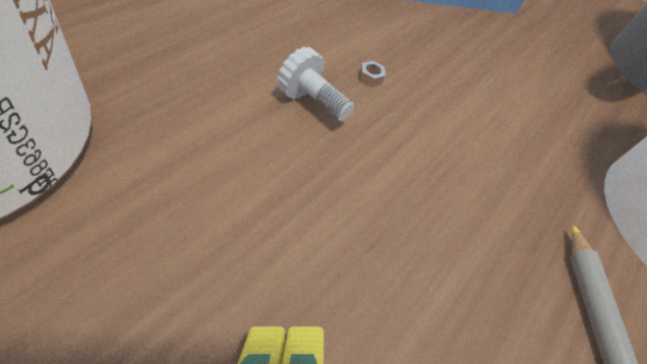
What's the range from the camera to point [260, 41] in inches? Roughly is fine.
7
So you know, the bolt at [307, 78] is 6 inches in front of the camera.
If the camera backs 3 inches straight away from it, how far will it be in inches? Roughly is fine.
9
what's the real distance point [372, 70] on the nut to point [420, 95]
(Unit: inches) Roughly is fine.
1
